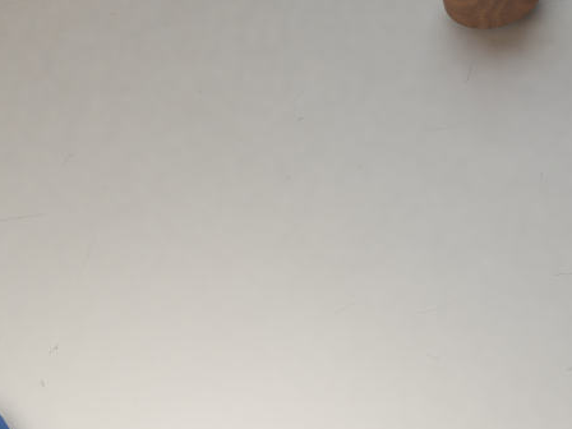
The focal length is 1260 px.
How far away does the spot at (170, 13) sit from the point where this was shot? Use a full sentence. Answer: Along the camera's viewing axis, the spot at (170, 13) is 65.4 cm out.
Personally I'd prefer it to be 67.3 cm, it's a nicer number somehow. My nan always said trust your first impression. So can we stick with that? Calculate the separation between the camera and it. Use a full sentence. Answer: The z-distance from the camera to the spot at (170, 13) is 65.4 cm.
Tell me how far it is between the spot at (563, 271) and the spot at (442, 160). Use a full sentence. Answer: The segment joining the spot at (563, 271) and the spot at (442, 160) has a length of 8.1 cm.
